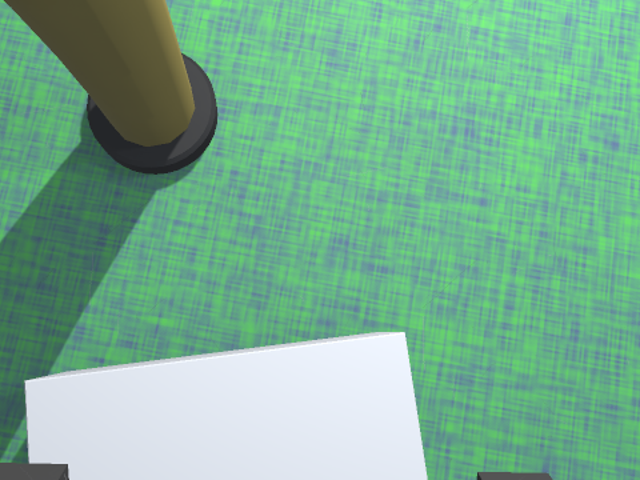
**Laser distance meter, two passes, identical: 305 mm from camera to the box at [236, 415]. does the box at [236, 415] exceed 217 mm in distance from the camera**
yep

